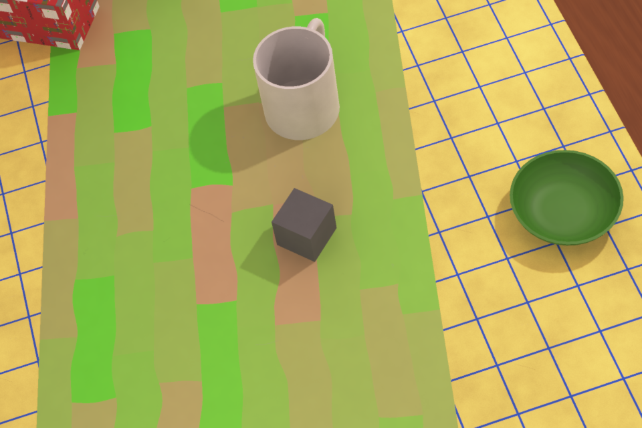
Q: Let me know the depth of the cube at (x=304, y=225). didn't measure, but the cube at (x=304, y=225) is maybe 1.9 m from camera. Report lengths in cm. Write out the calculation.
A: Real span: about 6.2 cm
Edges: (277, 212), (331, 236)
Apparent span = sqrt((331 - 277)^2 + (236 - 212)^2) = 59 px
Focal length: about 1260 px
Distance from the camera = focal length * real span / apparent span = 1260 * 6.2 / 59 = 132.4 cm
